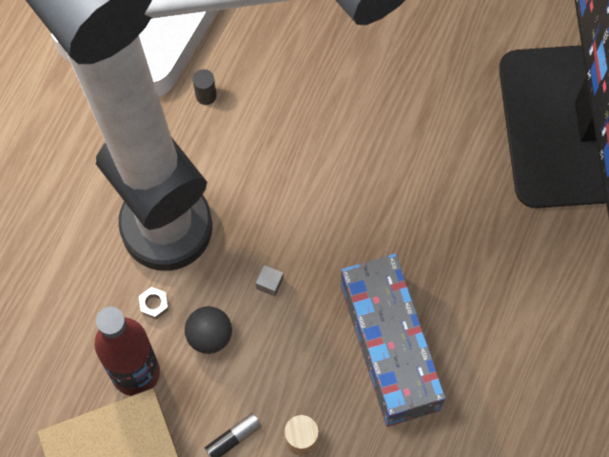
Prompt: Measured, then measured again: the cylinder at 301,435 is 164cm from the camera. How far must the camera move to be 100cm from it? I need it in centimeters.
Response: 64cm.

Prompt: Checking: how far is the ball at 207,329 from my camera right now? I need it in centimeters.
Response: 167cm.

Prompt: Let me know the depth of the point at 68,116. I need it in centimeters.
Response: 183cm.

